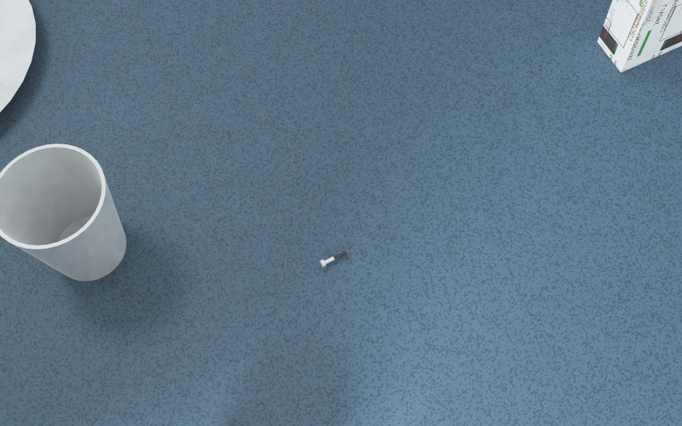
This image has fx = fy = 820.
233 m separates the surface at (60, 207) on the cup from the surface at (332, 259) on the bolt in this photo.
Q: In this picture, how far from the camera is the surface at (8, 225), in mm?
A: 630 mm.
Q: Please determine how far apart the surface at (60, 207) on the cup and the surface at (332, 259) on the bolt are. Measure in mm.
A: 233 m can't be right. It looks like about 233 mm.
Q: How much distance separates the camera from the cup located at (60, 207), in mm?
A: 693 mm.
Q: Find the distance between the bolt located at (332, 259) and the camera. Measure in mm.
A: 685 mm.
